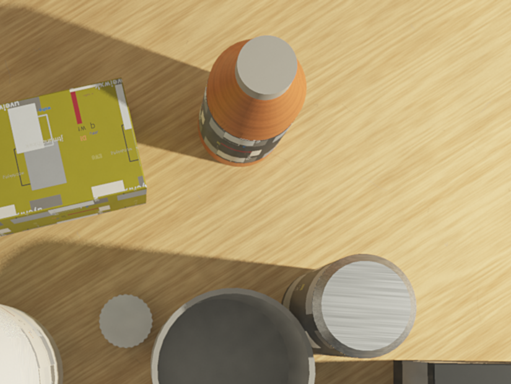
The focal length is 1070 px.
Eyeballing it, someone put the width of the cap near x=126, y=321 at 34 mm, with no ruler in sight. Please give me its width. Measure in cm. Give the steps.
Depth ~ 65.4 cm
Opposite edges: (100, 323), (151, 318)
Span in the image = sqrt((151 - 100)**2 + (323 - 318)**2) = 51 px
Physical span = depth * span in the image / focal length = 65.4 * 51 / 1070 = 3.1 cm
